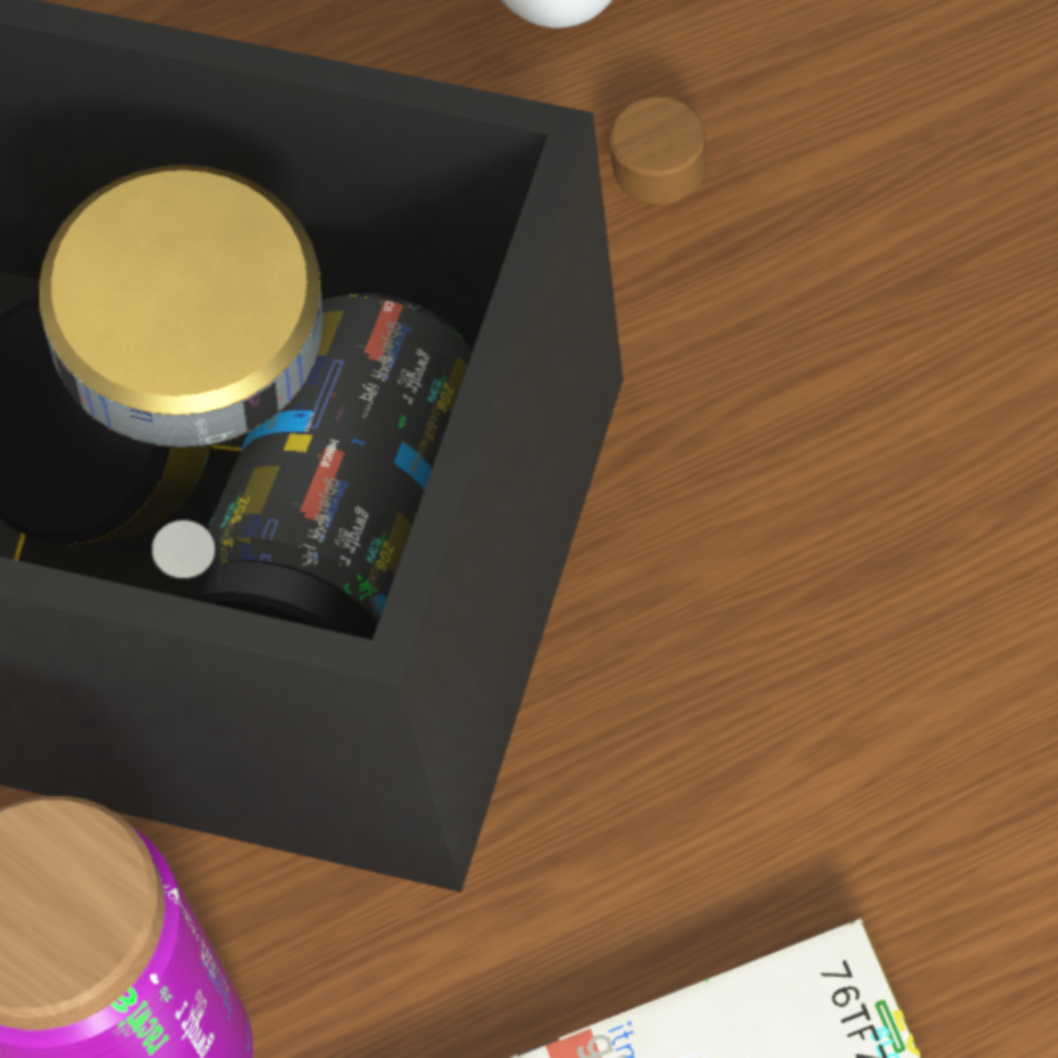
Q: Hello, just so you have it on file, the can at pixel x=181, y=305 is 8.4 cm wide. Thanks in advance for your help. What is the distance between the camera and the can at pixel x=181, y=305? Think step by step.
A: True size = 8.4 cm (your figure)
Edges: (47, 339), (318, 272)
Apparent size = √((318 − 47)² + (339 − 272)²) = 279 px
Focal length ≈ 2940 px
Depth = focal length × true size / apparent size = 2940 × 8.4 / 279 = 88.5 cm
